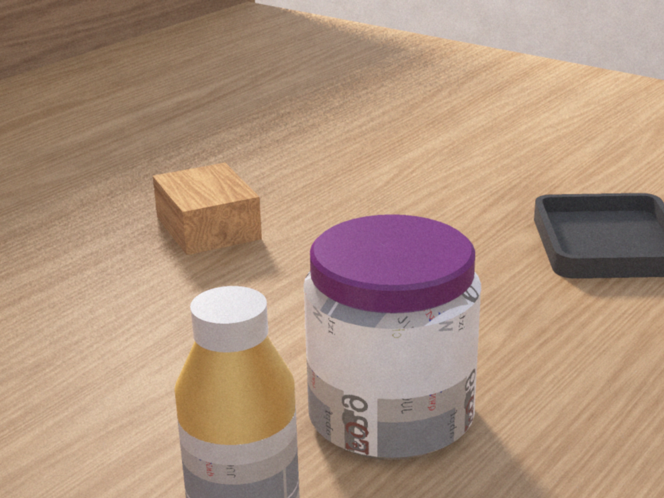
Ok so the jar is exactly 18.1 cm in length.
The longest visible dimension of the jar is 18.1 cm.
